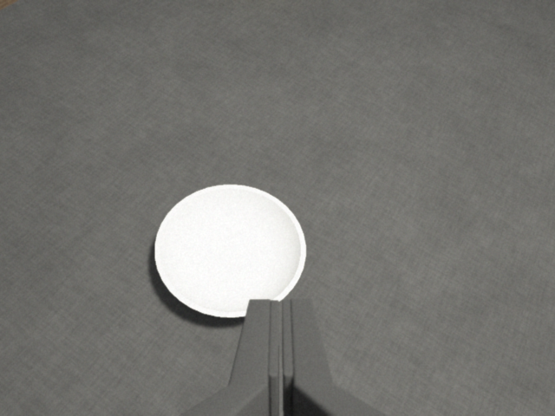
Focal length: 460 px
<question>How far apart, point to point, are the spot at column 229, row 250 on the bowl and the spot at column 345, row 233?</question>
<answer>8.5 cm</answer>
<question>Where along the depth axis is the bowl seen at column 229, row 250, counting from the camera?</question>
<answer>31.3 cm</answer>
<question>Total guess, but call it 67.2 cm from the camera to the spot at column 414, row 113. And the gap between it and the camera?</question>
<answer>41 cm</answer>
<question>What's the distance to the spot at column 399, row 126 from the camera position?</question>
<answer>39.9 cm</answer>
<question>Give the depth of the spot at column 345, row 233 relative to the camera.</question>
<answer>33.4 cm</answer>
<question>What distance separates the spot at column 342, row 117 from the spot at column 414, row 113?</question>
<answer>6.7 cm</answer>
